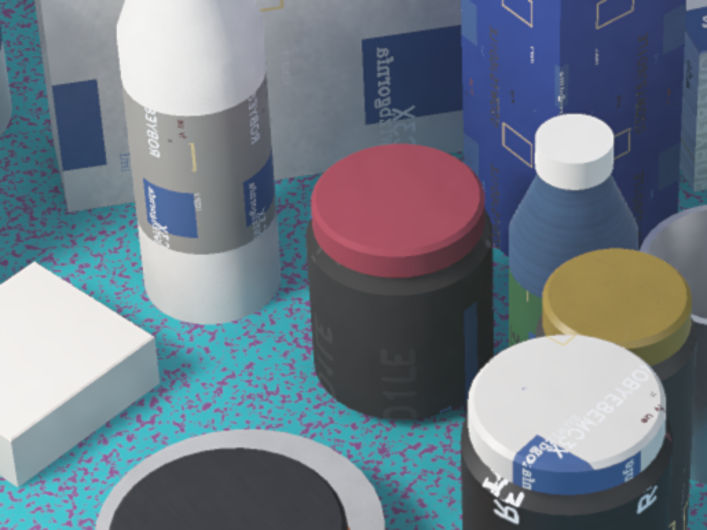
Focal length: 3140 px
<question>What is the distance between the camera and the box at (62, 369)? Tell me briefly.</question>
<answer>About 1.3 meters from the camera.</answer>
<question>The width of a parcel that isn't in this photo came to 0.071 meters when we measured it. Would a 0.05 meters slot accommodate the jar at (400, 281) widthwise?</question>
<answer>no</answer>
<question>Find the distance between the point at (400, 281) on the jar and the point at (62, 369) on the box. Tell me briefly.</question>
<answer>roughly 0.15 meters</answer>
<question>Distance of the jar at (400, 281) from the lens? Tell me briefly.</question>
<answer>Around 1.26 meters.</answer>
